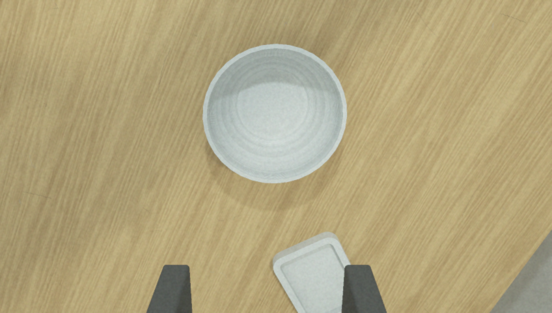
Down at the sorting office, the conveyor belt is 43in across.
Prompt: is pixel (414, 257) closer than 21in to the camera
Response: Yes.

